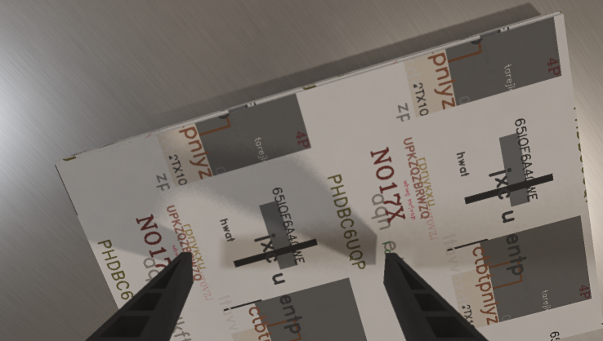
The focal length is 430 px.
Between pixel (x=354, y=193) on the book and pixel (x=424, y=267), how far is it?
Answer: 4 centimeters.
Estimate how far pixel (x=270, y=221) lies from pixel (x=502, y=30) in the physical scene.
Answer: 10.3 centimeters.
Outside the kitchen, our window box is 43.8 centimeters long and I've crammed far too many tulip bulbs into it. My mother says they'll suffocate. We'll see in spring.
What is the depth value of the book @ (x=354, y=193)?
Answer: 15.6 centimeters.
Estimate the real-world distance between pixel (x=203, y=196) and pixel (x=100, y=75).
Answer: 5.8 centimeters.
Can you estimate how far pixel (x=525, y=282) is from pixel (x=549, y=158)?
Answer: 4.9 centimeters.
